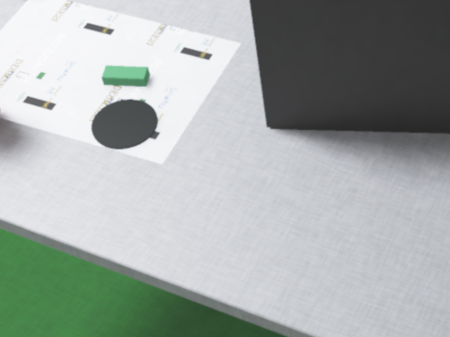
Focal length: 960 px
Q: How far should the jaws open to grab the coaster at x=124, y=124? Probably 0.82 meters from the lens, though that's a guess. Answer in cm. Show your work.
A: Depth ≈ 142.5 cm
Edges: (91, 124), (157, 124)
Size in pixels = 157 - 91 = 66 px
Real size = depth · size in pixels / focal length = 142.5 · 66 / 960 = 9.8 cm
